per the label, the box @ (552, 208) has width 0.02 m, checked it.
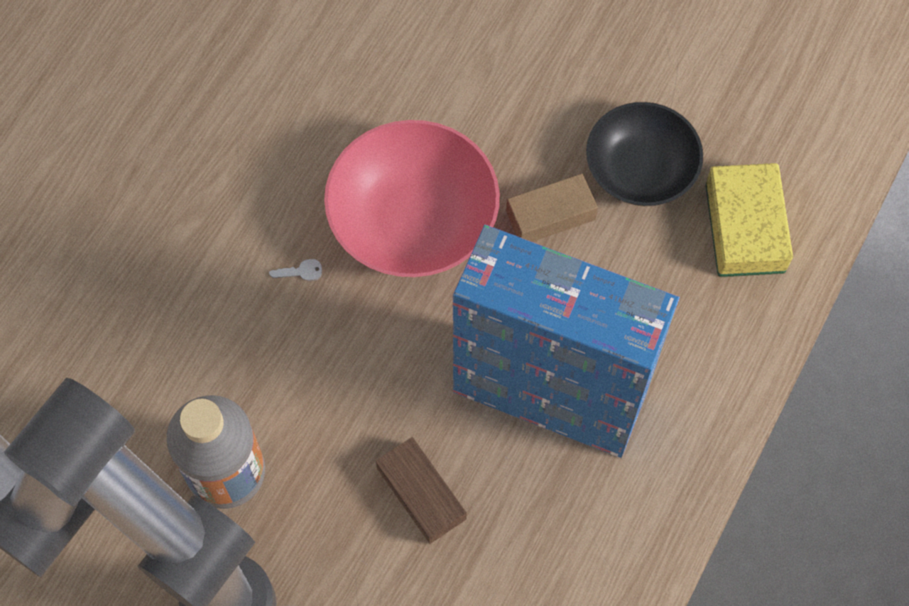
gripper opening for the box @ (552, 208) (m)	0.02
